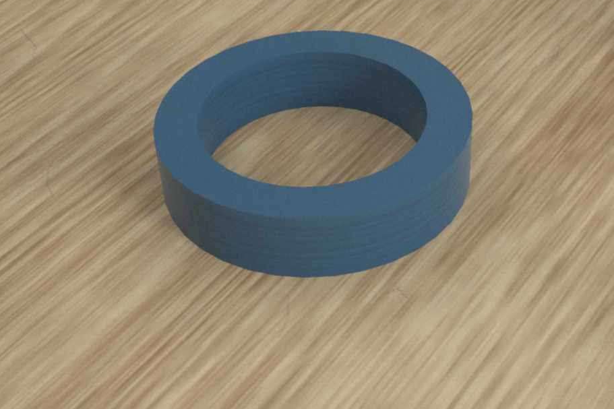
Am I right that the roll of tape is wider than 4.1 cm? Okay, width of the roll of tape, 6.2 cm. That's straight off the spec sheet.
Yes.
